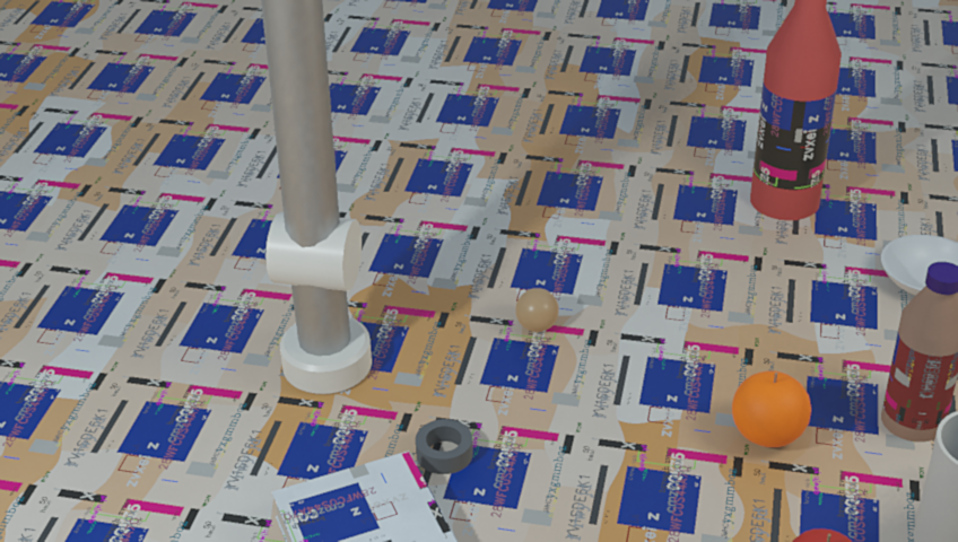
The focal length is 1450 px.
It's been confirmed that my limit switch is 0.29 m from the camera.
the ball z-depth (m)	1.4
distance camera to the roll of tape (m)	1.26
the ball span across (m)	0.04
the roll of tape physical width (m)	0.05
